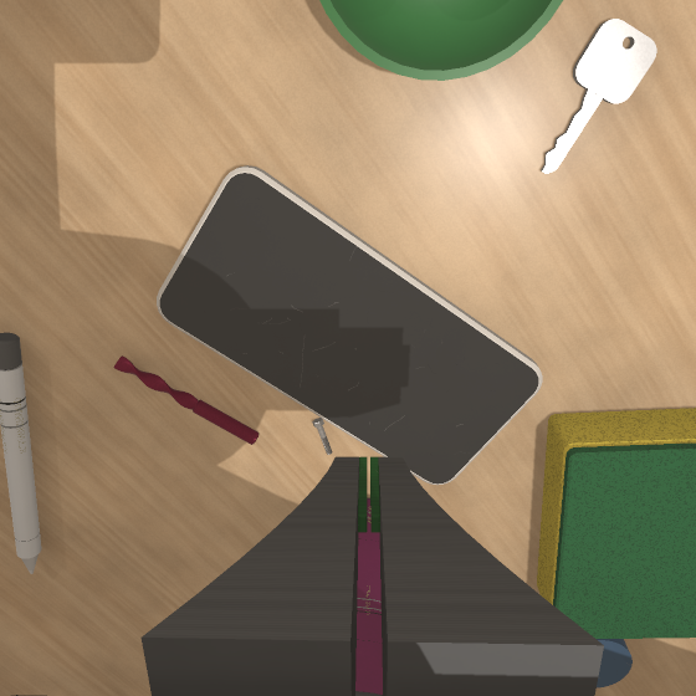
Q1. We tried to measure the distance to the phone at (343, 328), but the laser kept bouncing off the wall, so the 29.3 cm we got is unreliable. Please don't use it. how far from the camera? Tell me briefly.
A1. Its depth is about 24.3 cm.

